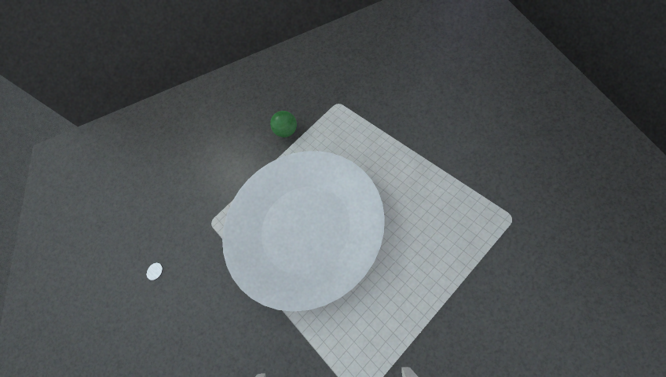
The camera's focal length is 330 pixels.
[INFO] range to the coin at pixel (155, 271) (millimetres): 458
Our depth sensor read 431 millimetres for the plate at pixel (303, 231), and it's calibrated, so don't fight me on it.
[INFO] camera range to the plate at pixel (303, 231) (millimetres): 431
